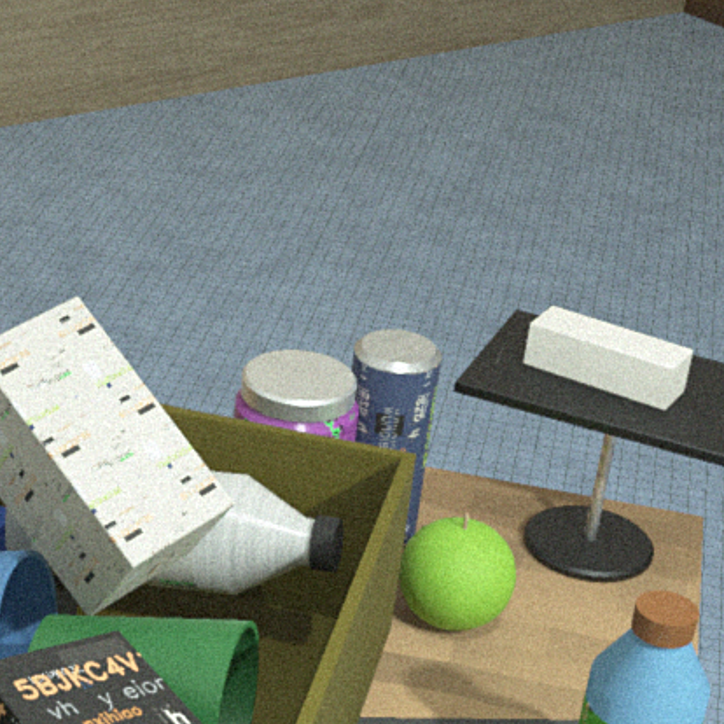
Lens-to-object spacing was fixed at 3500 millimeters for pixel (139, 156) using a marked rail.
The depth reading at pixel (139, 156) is 3500 millimeters.
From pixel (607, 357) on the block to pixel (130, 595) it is 312 millimeters.
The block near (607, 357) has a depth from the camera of 1124 millimeters.
